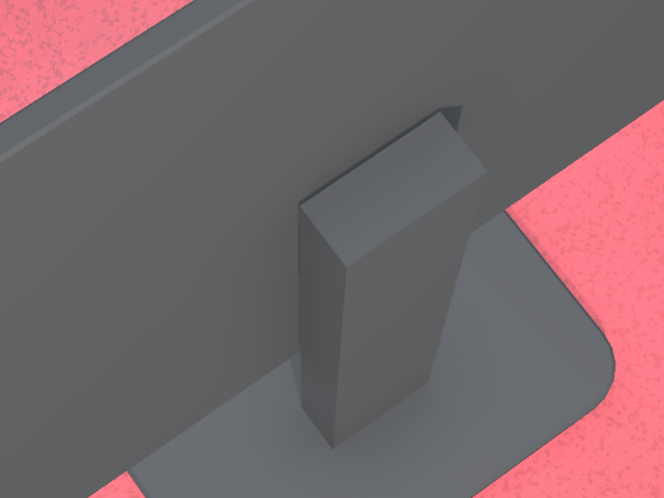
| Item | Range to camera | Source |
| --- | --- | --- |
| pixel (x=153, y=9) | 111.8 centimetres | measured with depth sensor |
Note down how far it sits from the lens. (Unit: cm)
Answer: 111.8 centimetres
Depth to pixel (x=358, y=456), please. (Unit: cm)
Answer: 101 centimetres
